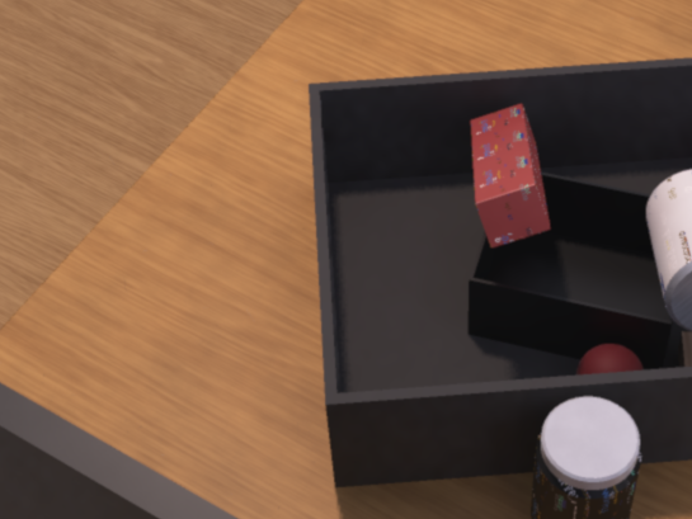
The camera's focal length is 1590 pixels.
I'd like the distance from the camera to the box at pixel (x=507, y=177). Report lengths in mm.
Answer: About 1136 millimetres.
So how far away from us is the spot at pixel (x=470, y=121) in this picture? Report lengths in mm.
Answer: About 1308 millimetres.
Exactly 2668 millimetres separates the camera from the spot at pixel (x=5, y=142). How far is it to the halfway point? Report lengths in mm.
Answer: 1334 millimetres.
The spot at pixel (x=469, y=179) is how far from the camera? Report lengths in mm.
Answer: About 1359 millimetres.
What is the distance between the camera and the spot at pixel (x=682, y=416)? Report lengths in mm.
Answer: About 1138 millimetres.
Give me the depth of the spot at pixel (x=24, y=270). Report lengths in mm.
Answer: About 2508 millimetres.
